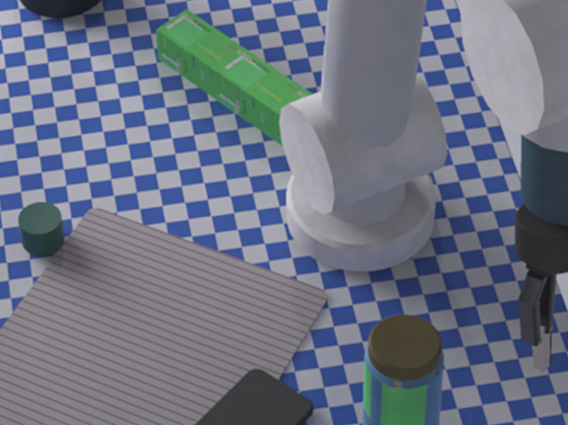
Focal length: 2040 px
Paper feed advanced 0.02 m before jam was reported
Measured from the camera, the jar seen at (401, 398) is 1.58 m away.
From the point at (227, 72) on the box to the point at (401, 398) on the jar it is 0.47 m.
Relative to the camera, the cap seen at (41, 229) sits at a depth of 1.82 m.
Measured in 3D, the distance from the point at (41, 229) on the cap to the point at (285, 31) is 0.36 m.
